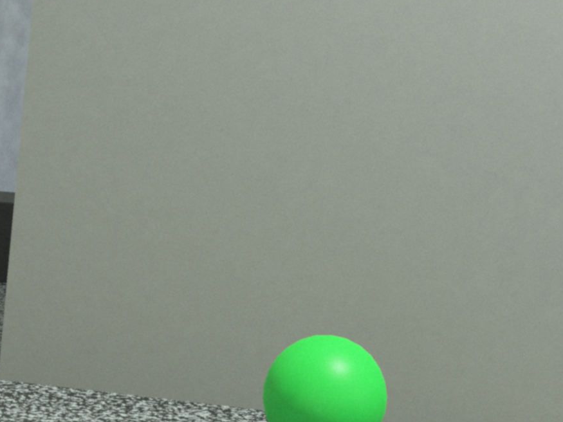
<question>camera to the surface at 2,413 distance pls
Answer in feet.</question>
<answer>4.5</answer>
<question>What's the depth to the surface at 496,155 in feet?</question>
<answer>4.7</answer>
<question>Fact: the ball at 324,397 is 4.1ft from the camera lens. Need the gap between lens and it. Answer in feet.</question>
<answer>4.1</answer>
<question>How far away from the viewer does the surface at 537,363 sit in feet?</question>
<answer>4.5</answer>
